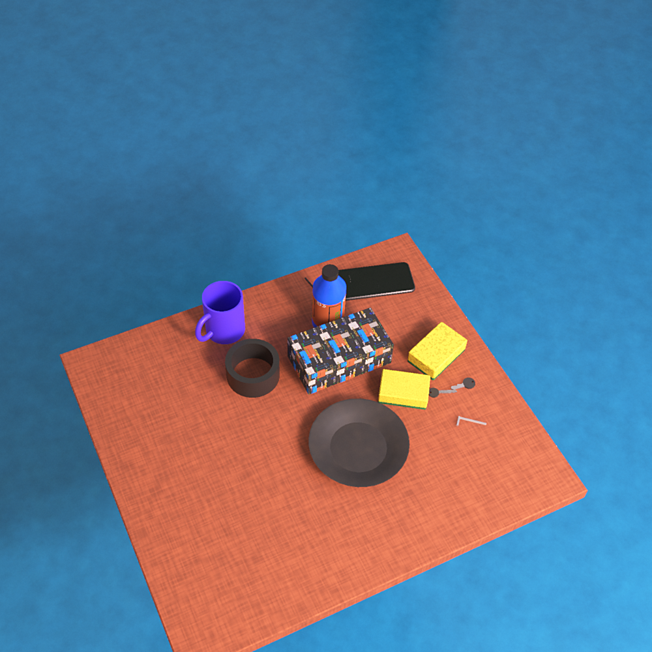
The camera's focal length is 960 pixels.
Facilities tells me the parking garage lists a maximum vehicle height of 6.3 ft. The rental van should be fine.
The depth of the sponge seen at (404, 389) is 5.6 ft.
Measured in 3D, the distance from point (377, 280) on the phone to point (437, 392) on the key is 0.9 ft.
